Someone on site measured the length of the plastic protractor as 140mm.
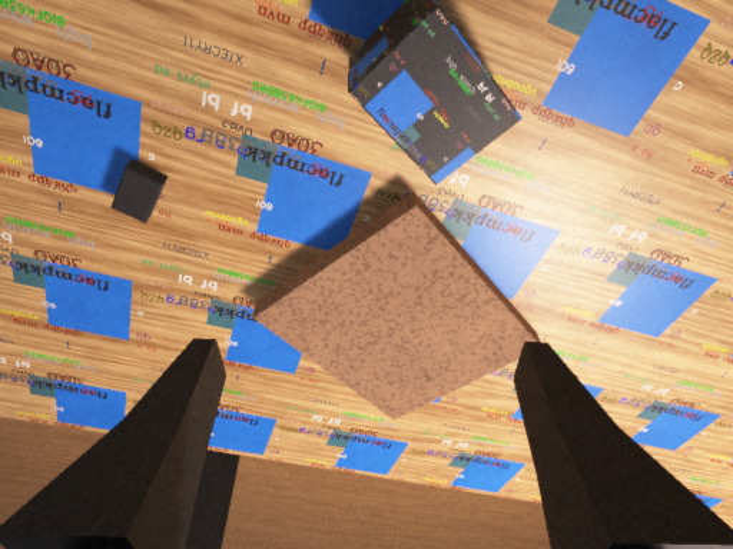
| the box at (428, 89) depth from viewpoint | 274mm |
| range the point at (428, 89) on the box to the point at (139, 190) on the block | 237mm |
